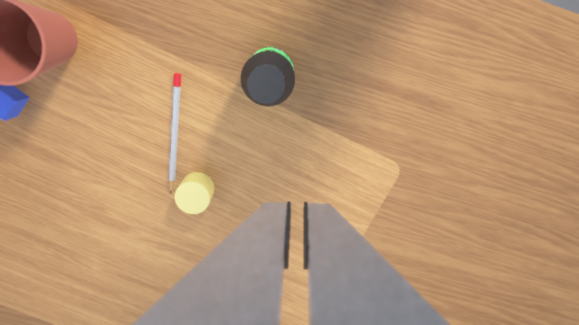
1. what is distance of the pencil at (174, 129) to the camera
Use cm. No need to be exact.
47 cm.
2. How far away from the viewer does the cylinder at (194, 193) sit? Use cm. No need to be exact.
46 cm.
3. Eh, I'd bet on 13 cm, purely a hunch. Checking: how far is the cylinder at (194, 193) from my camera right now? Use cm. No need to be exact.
46 cm.
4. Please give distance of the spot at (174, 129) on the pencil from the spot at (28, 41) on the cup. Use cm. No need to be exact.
17 cm.
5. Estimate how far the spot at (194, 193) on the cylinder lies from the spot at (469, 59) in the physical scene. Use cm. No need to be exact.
32 cm.
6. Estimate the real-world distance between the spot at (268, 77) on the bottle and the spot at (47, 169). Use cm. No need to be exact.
30 cm.
